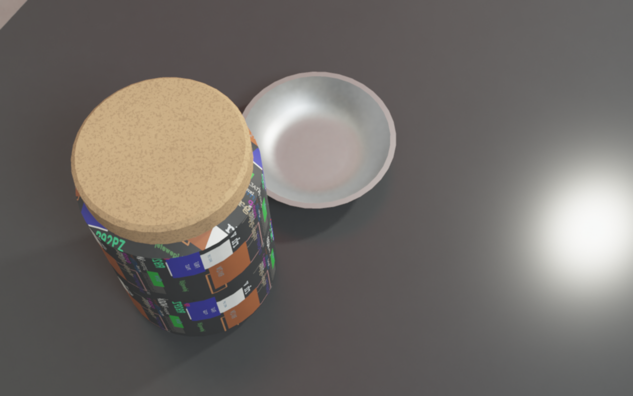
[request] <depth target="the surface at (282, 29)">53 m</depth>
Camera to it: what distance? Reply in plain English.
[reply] About 52.9 centimeters, going by the photo. Is 53 m a typo?
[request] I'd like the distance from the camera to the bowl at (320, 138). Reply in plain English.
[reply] 48.7 centimeters from the camera.
